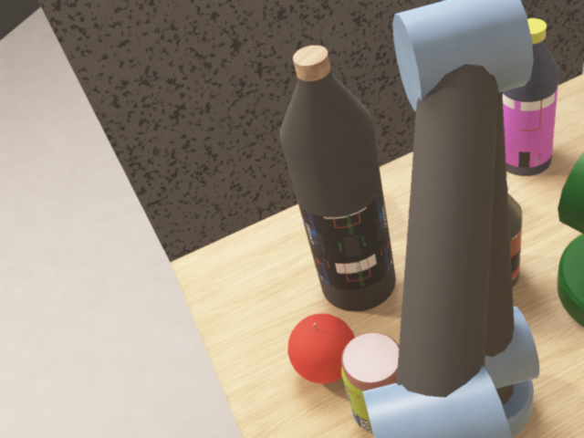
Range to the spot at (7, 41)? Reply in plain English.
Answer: Approximately 3.424 m.
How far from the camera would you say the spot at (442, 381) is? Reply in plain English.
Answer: I'd estimate 0.379 m.
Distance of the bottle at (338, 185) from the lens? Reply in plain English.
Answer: Roughly 0.64 m.
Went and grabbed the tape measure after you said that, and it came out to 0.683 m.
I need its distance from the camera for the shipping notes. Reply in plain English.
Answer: The camera is 0.683 m from the bottle at (338, 185).
